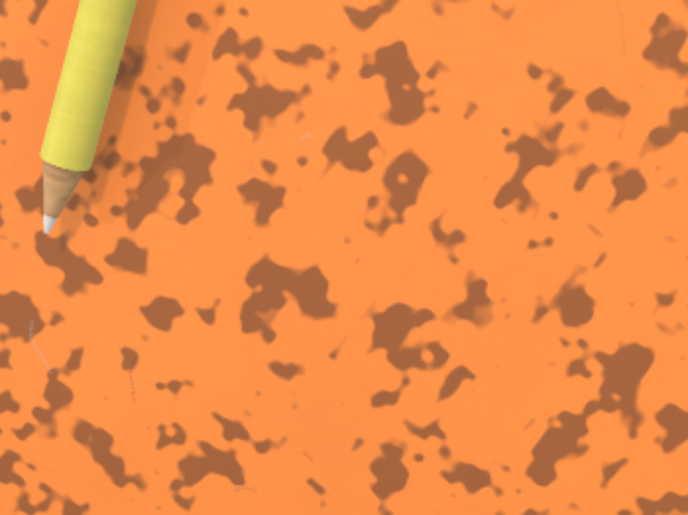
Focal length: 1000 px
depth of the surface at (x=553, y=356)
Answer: approximately 18 centimeters
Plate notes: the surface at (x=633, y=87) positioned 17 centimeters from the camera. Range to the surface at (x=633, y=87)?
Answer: 17 centimeters
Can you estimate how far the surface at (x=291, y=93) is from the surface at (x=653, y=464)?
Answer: approximately 10 centimeters
